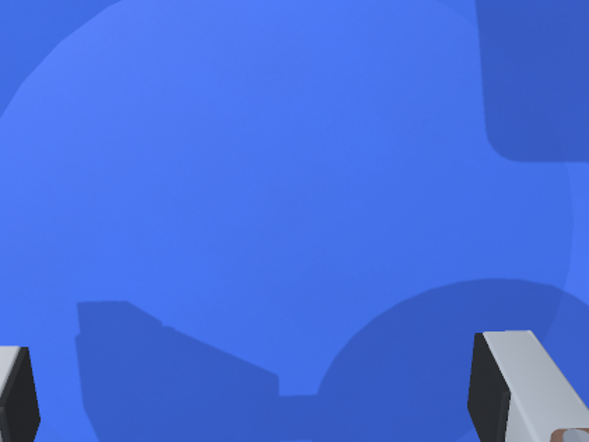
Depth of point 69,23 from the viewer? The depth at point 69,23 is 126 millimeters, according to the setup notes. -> 126 millimeters
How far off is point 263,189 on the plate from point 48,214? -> 36 millimeters
